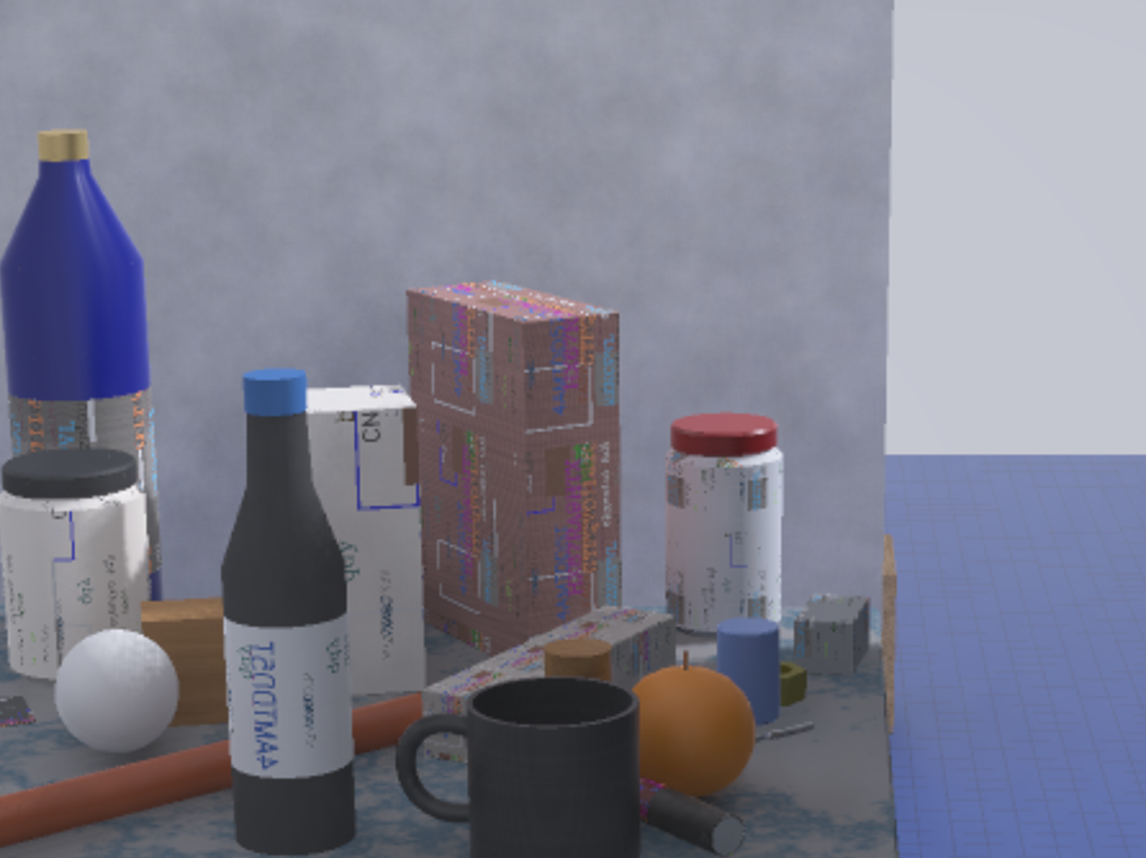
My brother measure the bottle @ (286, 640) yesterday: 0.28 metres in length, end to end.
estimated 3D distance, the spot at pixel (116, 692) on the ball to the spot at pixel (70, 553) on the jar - 0.19 metres
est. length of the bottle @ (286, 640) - 0.28 metres
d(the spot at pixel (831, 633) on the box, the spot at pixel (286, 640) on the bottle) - 0.49 metres
